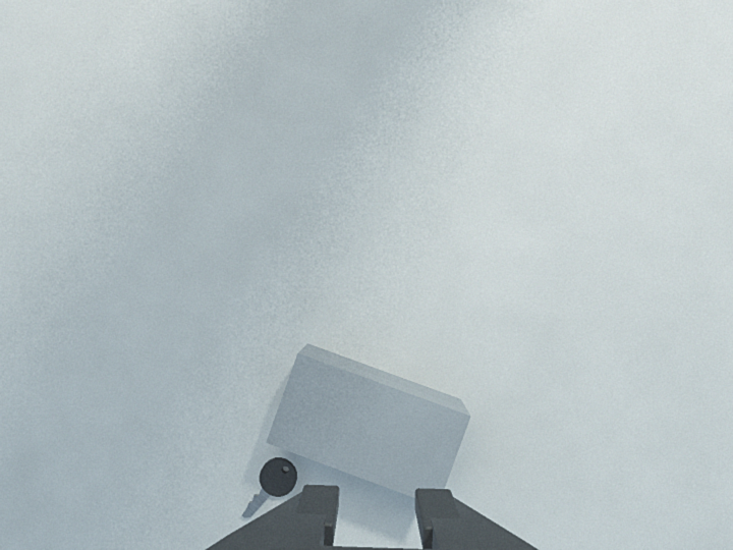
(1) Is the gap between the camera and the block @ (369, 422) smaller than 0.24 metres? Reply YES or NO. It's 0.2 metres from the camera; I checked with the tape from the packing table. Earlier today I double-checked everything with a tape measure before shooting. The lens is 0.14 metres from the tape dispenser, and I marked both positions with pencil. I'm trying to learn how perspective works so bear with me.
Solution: YES
